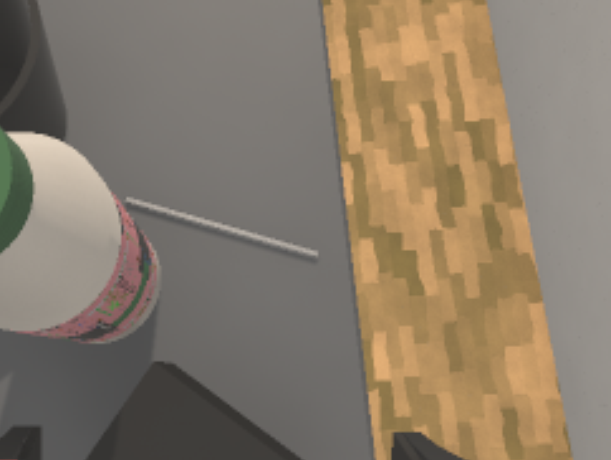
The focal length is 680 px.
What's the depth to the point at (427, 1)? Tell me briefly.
In camera coordinates, the point at (427, 1) has a depth of 1065 millimetres.
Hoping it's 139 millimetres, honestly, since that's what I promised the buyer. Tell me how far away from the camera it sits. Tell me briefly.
The camera is separated from the point at (427, 1) by 1065 millimetres.
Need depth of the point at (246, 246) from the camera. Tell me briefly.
Measured from the camera, the point at (246, 246) is 261 millimetres away.
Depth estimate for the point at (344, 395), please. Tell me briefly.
The camera sees the point at (344, 395) at a depth of 254 millimetres.
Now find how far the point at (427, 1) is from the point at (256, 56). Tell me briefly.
Straight-line distance, the point at (256, 56) to the point at (427, 1): 859 millimetres.
